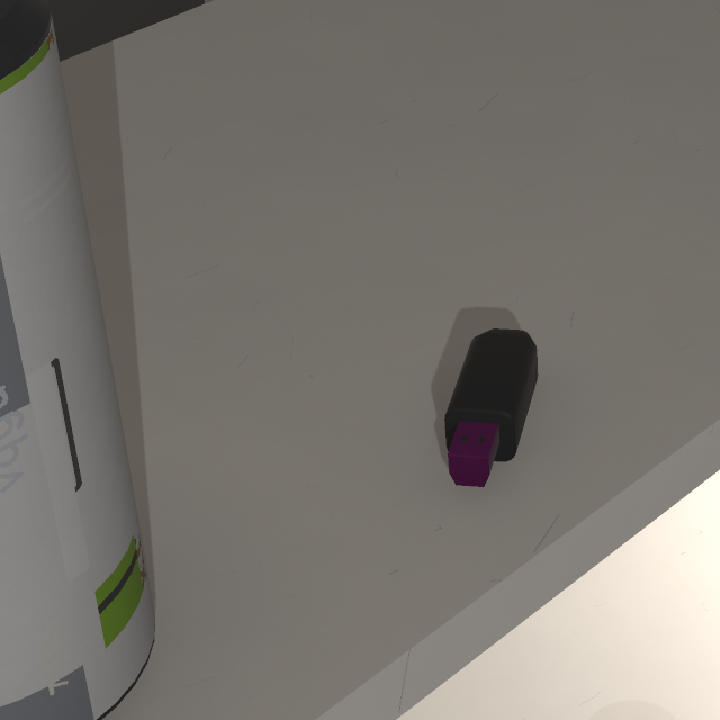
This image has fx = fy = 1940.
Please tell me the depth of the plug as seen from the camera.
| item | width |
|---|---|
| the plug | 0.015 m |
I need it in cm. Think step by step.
Real size = 1.5 cm, as given
Endpoints: (452, 397), (526, 418)
Size in the image = √((526 - 452)² + (418 - 397)²) = 77 px
Distance = focal length · real size / size in the image = 1940 · 1.5 / 77 = 37.8 cm
